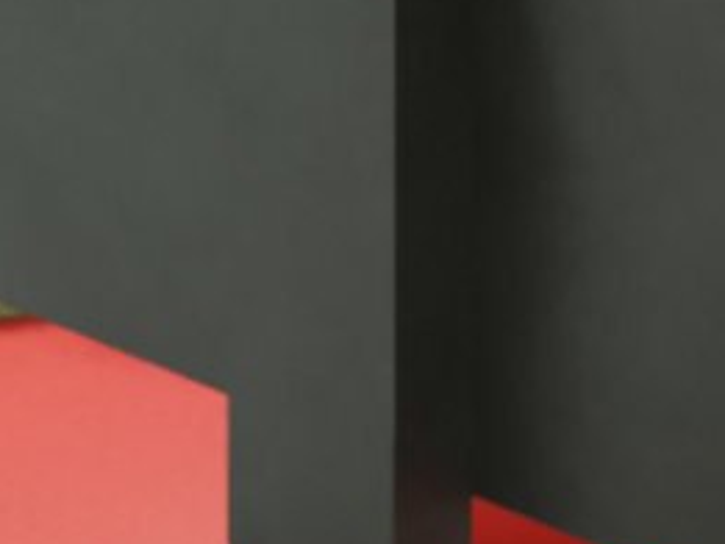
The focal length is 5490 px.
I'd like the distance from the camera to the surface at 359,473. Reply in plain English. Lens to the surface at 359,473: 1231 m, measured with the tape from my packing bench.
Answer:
Roughly 1231 millimeters. The 1231 m figure must have the wrong number or unit.
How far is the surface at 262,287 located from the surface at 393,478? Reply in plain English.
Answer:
My estimate is 54 millimeters.
